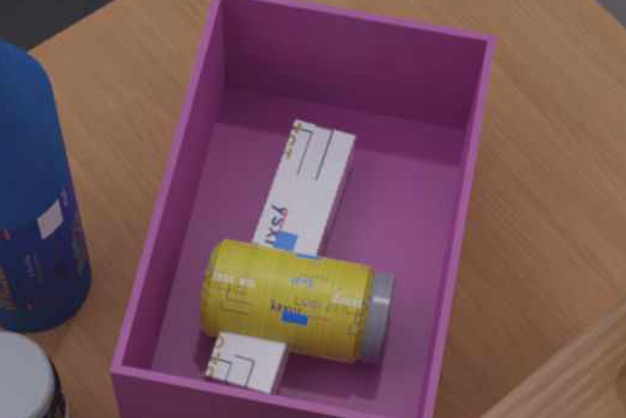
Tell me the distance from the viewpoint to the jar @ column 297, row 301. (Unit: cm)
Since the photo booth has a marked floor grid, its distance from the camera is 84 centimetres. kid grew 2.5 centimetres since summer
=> 84 centimetres
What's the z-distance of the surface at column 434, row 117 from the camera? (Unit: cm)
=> 95.7 centimetres
